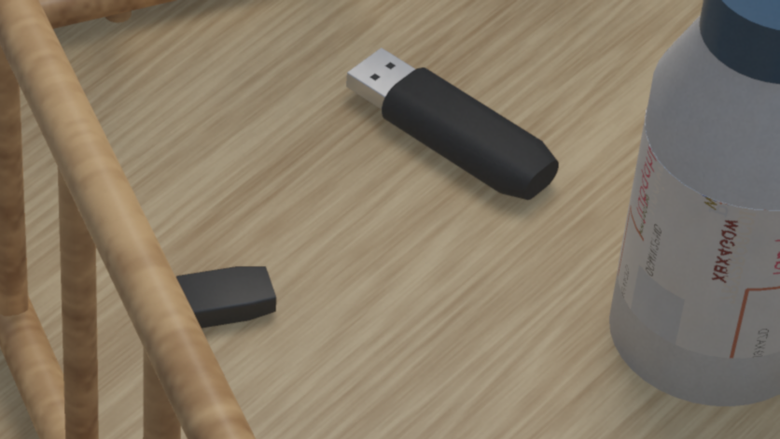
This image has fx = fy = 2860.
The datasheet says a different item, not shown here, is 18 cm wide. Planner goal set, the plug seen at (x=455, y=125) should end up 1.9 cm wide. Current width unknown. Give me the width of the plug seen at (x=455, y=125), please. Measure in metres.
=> ~0.015 meters.
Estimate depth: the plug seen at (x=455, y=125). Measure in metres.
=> ~0.632 meters.
